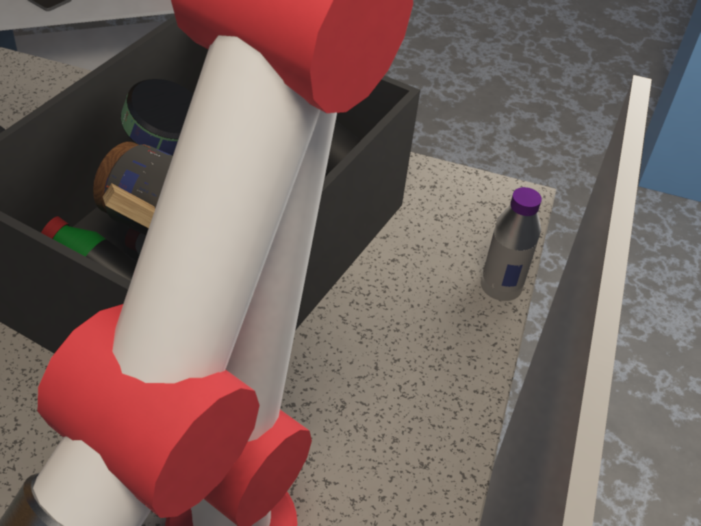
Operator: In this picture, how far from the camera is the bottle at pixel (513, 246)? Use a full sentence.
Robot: The distance from the camera to the bottle at pixel (513, 246) is 95.3 centimetres.
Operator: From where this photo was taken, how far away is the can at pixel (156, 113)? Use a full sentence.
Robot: Seen from the camera, the can at pixel (156, 113) lies at a depth of 95.6 centimetres.
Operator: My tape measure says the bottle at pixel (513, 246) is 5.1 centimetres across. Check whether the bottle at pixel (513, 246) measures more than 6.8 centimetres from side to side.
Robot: Nope.
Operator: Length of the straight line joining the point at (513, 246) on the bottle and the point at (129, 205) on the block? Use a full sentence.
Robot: Going straight from the point at (513, 246) on the bottle to the point at (129, 205) on the block covers 43.1 centimetres.
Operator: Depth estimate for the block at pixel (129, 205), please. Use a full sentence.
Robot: The z-distance from the camera to the block at pixel (129, 205) is 94.1 centimetres.
